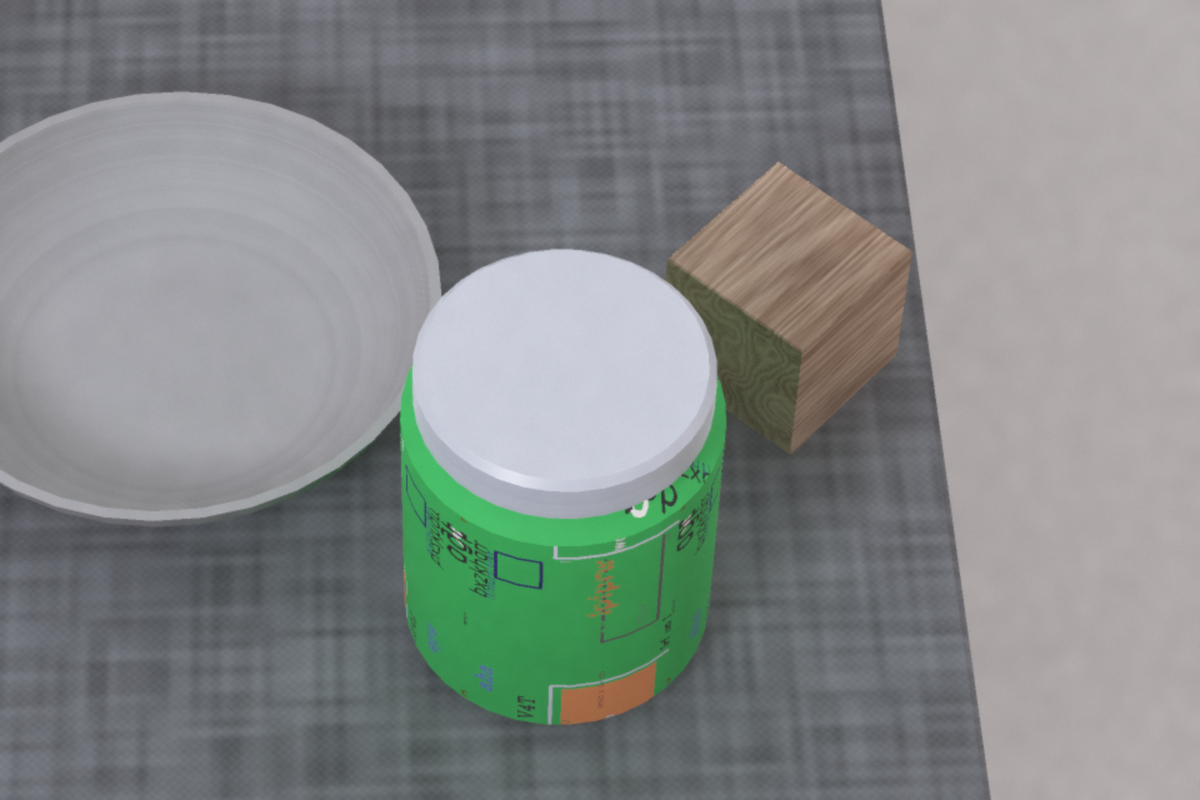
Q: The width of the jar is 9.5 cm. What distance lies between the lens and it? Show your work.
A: Actual span ≈ 9.5 cm (as stated)
Edges: (401, 486), (719, 486)
Apparent span = 719 − 401 = 318 px
Focal length ≈ 3690 px
Depth = focal length × actual span / apparent span = 3690 × 9.5 / 318 = 110.2 cm
